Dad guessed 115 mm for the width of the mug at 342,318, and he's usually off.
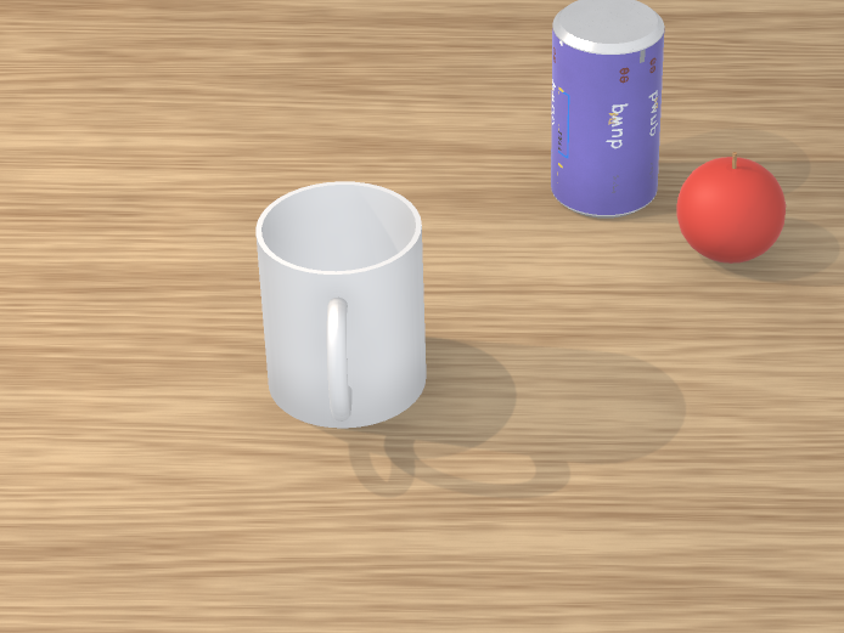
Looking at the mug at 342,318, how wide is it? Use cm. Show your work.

Depth ≈ 118.4 cm
Opposite edges: (262, 307), (424, 301)
Size in the image = sqrt((424 - 262)^2 + (307 - 301)^2) = 162 px
Focal length ≈ 2250 px
Actual size = depth * size in the image / focal length = 118.4 * 162 / 2250 = 8.5 cm
